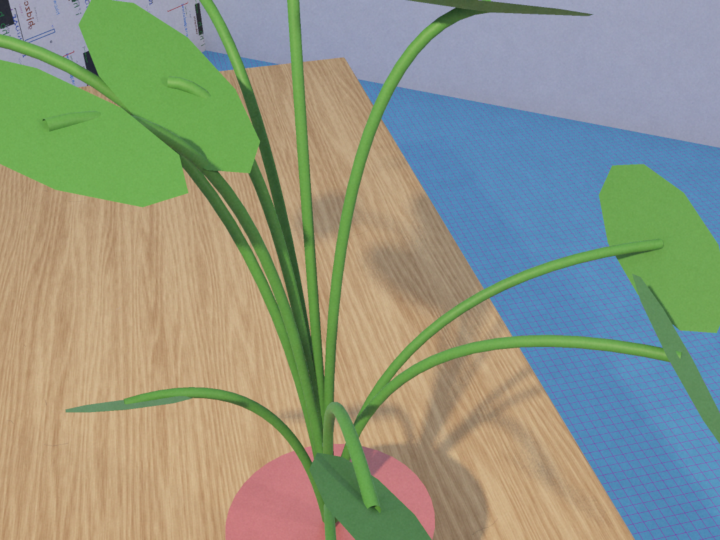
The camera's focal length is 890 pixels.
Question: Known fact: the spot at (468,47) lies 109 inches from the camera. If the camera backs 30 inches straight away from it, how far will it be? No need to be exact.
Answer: It works out to 139 inches.

